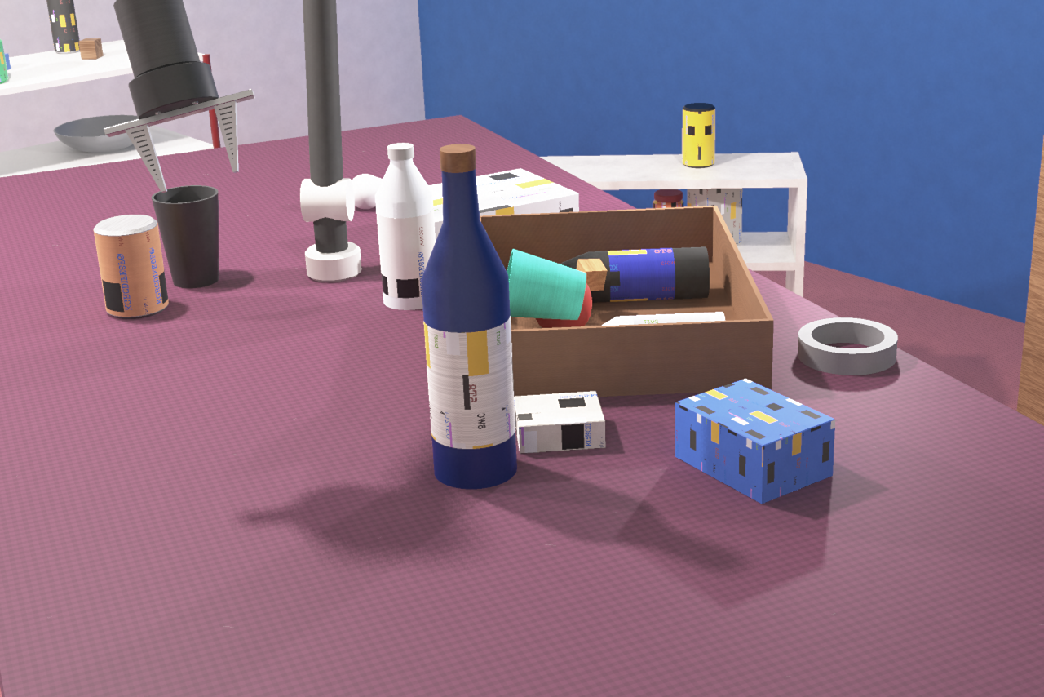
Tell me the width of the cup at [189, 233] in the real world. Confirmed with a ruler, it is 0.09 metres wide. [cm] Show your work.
Physical span ≈ 9.0 cm (from the question)
Answer: 9.0 cm
